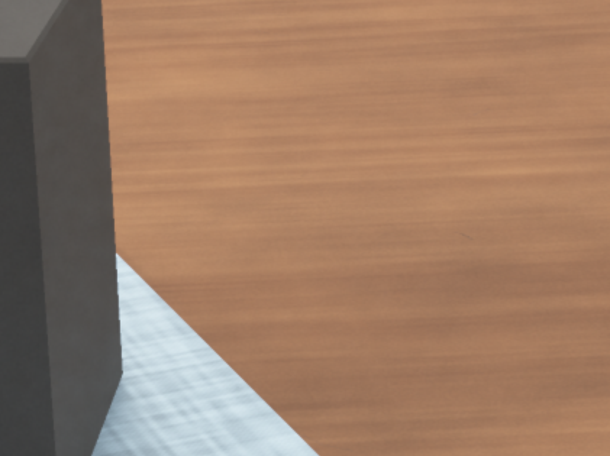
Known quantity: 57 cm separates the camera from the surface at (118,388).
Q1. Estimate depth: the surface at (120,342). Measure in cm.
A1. 57.2

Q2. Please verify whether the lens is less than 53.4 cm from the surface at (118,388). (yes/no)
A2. no

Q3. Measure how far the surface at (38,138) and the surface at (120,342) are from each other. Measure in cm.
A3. 10.2

